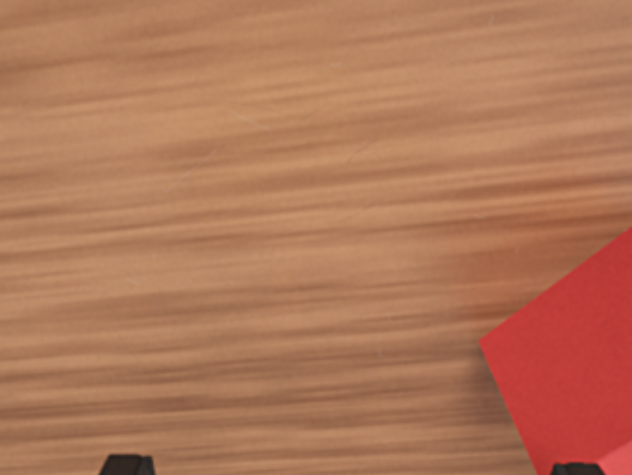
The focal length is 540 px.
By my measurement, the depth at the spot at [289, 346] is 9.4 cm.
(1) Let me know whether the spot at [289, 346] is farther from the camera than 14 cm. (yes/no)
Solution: no
